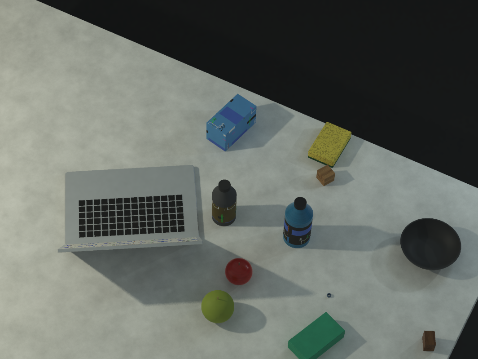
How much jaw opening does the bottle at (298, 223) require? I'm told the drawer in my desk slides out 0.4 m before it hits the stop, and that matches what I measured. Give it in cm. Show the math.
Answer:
Depth ≈ 292.7 cm
Edges: (284, 221), (311, 224)
Size in the image = sqrt((311 - 284)^2 + (224 - 221)^2) = 27 px
Focal length ≈ 1210 px
Actual size = depth * size in the image / focal length = 292.7 * 27 / 1210 = 6.5 cm
